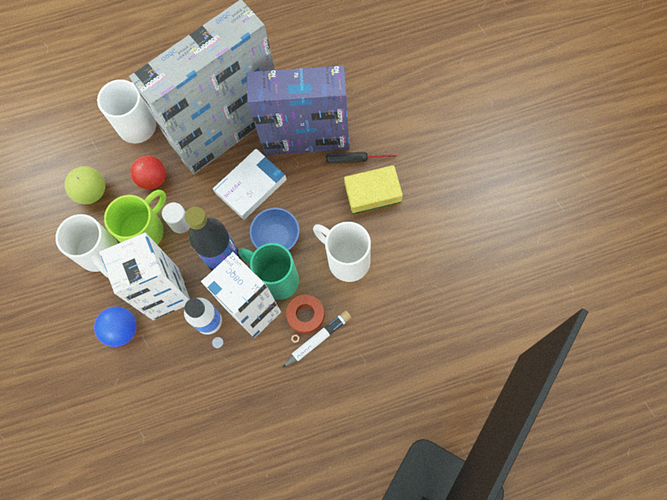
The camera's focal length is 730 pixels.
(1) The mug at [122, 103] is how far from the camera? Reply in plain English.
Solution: Its depth is about 1375 mm.
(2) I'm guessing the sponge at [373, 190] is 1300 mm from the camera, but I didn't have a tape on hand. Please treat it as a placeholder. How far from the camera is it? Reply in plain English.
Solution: It's 1302 mm away.
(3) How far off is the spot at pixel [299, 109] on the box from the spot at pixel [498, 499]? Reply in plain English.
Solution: Looks like 709 mm.
